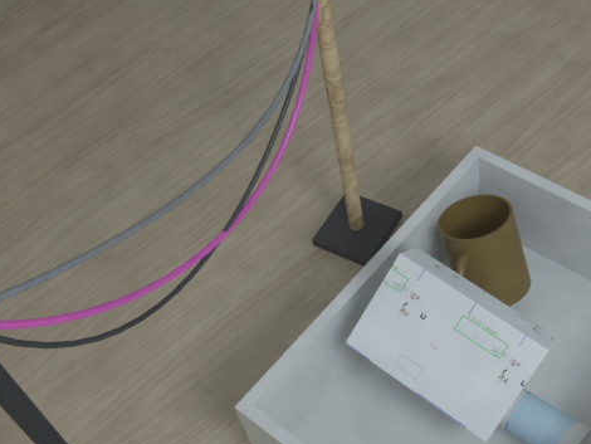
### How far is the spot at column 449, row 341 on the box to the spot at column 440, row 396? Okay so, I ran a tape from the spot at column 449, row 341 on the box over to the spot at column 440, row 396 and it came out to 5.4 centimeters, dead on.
5.4 centimeters

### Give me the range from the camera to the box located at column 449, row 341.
84.9 centimeters from the camera.

